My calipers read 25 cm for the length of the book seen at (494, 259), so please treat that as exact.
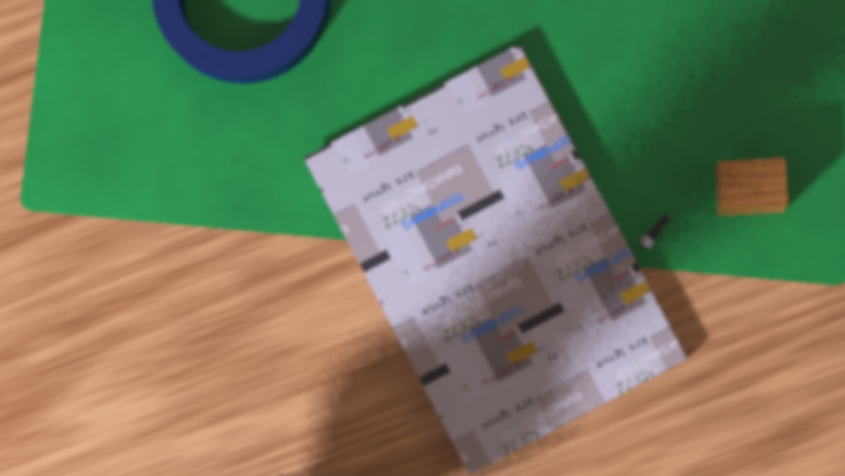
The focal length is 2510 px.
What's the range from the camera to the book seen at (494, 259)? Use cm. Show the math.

True size = 25.0 cm (given)
Edges: (410, 100), (578, 415)
Apparent size = sqrt((578 - 410)^2 + (415 - 100)^2) = 357 px
Depth = focal length * true size / apparent size = 2510 * 25.0 / 357 = 175.8 cm
